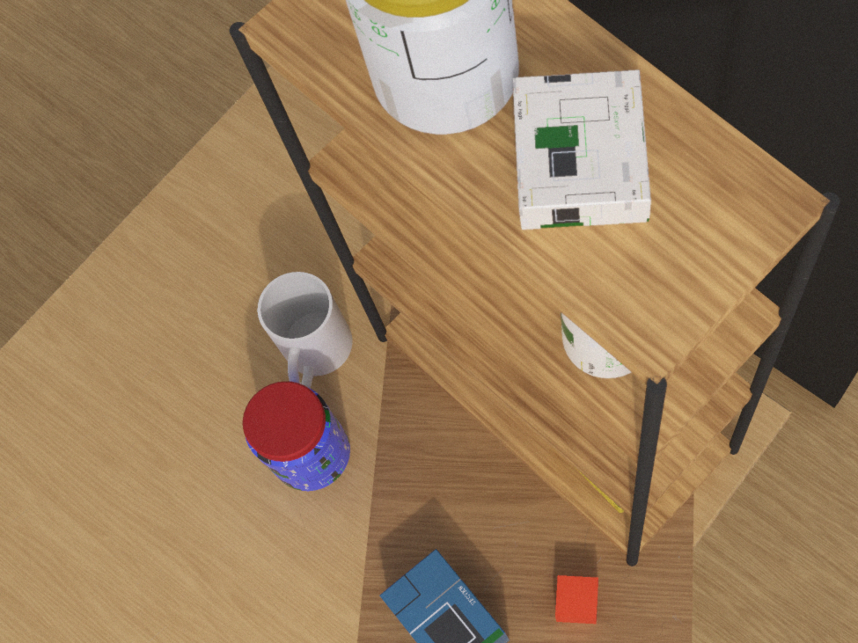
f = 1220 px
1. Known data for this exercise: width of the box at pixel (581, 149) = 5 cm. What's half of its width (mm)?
25 millimetres
